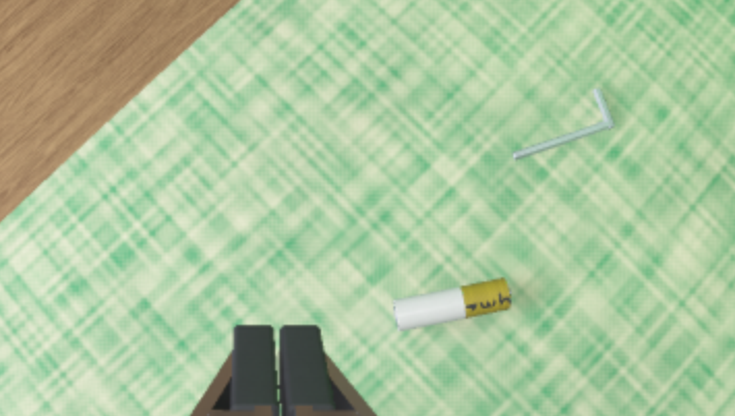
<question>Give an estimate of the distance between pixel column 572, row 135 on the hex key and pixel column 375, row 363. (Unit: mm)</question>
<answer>approximately 136 mm</answer>
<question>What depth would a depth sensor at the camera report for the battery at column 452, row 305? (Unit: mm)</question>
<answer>approximately 365 mm</answer>
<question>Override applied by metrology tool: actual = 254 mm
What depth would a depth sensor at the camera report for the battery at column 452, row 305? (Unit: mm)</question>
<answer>254 mm</answer>
